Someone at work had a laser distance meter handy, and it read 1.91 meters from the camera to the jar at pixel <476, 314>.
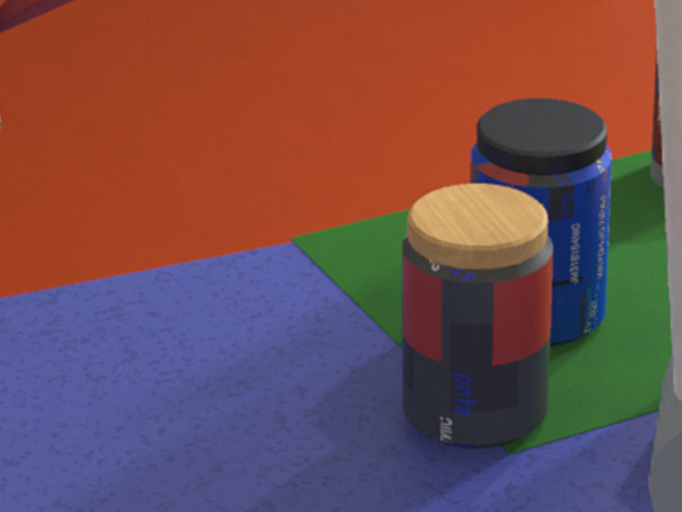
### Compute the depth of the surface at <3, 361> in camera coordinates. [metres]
2.1 meters.

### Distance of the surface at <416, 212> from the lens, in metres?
1.94 meters.

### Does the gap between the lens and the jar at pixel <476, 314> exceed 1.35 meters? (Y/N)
Y.

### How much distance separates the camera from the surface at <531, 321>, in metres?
1.93 meters.

